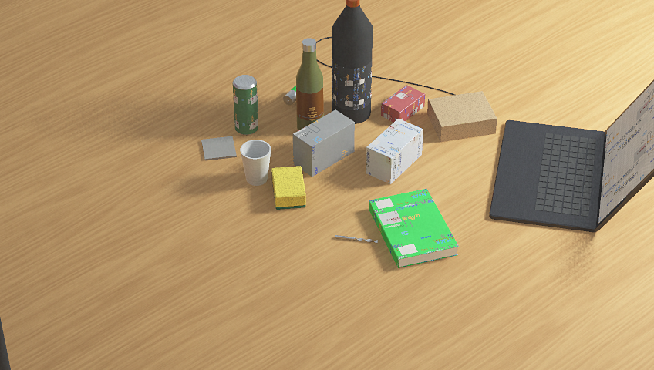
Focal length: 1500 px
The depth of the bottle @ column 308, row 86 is 3.26 m.
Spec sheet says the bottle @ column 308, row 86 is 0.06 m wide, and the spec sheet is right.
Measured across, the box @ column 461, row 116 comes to 0.15 m.
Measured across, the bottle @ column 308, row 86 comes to 0.06 m.
